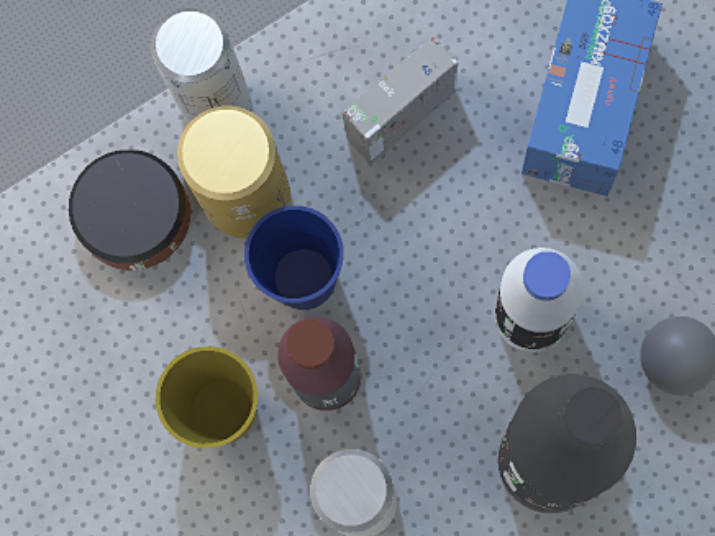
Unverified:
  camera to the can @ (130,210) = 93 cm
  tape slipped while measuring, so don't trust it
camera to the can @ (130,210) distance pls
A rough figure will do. ~112 cm
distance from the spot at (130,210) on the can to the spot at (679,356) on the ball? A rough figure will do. ~41 cm
